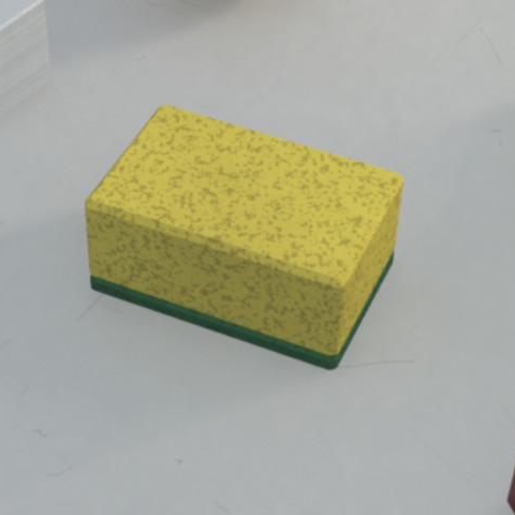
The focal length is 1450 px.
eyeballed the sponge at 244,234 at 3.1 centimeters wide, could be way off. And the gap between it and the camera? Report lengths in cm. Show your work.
Physical size ≈ 6.7 cm
Edge pixels: (206, 327), (271, 136)
Apparent size = √((271 - 206)² + (327 - 136)²) = 202 px
Depth = focal length · physical size / apparent size = 1450 · 6.7 / 202 = 48.1 cm
